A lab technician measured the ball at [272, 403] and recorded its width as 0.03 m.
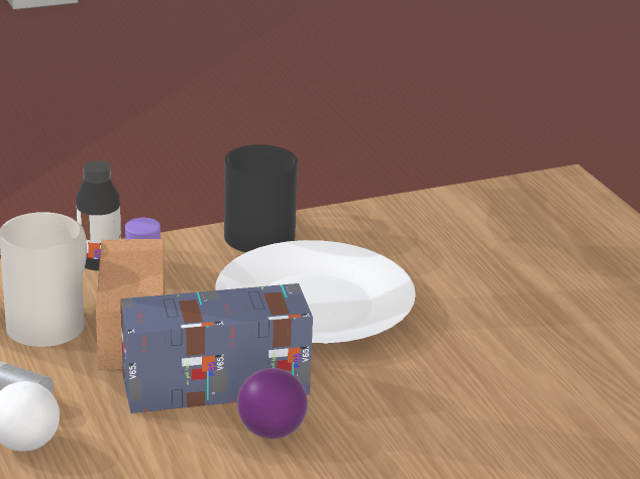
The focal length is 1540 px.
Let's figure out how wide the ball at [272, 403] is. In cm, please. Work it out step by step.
Physical span = 3.0 cm (given)
So the width is 3.0 cm.
